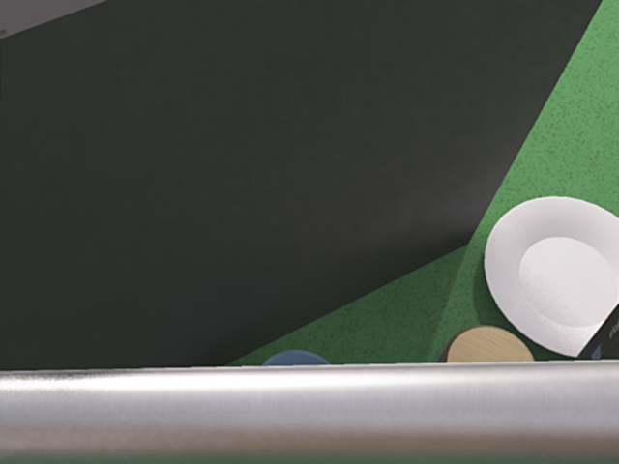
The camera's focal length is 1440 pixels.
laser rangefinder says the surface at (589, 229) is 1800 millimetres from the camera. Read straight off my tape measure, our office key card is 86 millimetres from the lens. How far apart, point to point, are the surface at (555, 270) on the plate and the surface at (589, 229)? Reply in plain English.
Measured point to point, the surface at (555, 270) on the plate and the surface at (589, 229) are 76 millimetres apart.
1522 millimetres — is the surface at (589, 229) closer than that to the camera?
no
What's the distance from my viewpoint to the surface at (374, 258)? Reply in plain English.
The distance from the camera to the surface at (374, 258) is 1617 millimetres.
